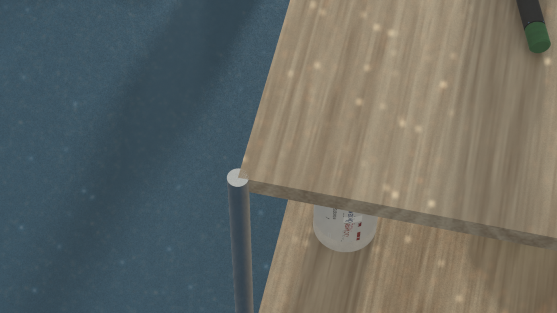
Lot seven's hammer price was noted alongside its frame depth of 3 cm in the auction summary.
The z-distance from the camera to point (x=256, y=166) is 63 cm.
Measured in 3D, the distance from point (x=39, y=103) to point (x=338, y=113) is 64 cm.
